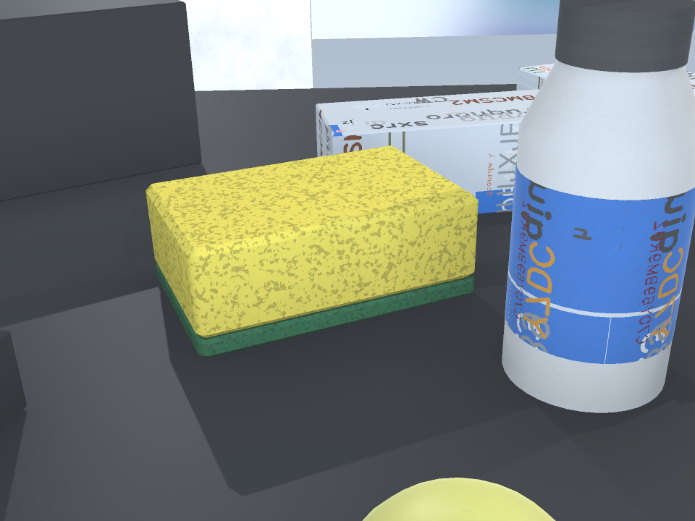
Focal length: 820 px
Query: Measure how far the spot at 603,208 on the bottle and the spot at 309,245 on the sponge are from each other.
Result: 0.086 m
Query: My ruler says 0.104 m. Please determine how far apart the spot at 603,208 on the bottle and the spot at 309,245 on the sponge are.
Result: 0.104 m
